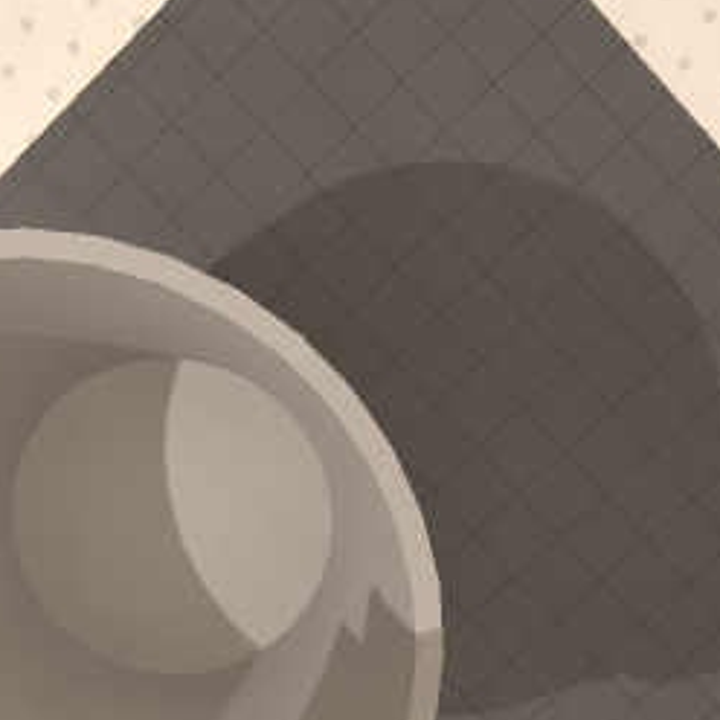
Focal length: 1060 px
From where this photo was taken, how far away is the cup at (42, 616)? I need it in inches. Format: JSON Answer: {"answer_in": 7.4}
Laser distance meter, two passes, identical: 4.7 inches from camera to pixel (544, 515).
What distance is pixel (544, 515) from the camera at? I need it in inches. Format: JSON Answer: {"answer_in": 4.7}
